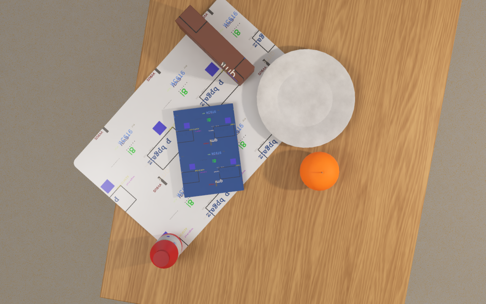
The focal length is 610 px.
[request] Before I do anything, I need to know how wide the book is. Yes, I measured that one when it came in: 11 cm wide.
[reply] 11 cm.
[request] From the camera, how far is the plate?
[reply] 112 cm.
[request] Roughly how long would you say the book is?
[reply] 16 cm.
